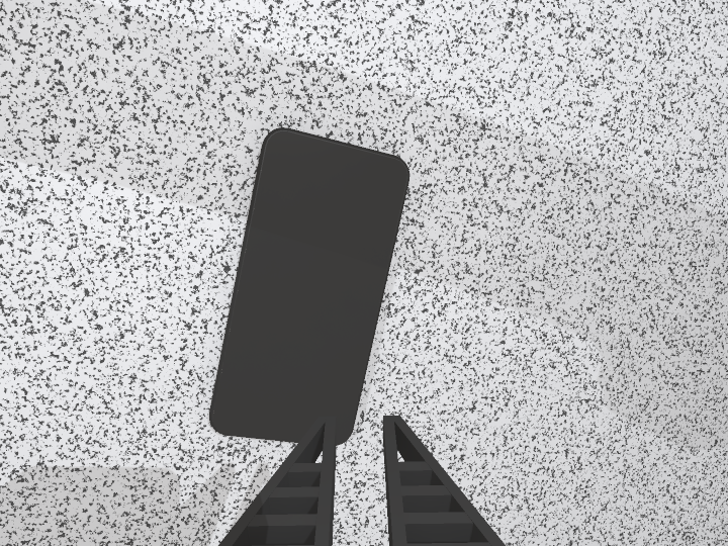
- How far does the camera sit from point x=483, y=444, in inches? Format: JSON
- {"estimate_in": 12.8}
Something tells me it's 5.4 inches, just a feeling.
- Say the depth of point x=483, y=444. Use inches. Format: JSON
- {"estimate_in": 12.8}
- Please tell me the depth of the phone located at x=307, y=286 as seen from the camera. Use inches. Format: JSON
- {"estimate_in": 10.9}
